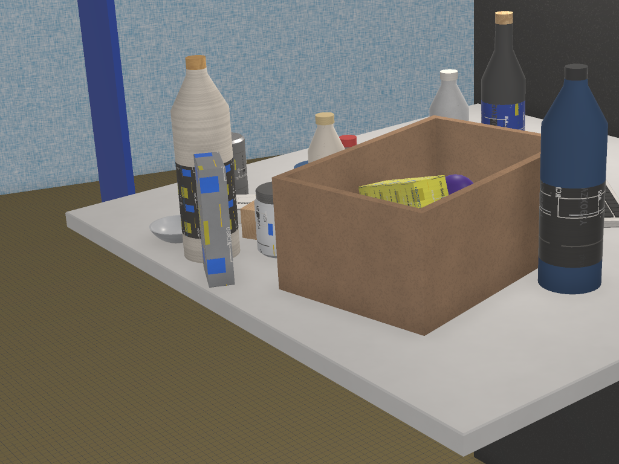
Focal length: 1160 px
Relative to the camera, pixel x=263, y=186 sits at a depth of 1.78 meters.
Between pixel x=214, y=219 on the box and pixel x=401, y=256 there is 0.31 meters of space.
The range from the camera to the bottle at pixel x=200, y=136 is 1.73 meters.
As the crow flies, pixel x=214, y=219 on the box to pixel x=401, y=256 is 0.31 meters.
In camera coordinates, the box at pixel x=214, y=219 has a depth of 1.68 meters.
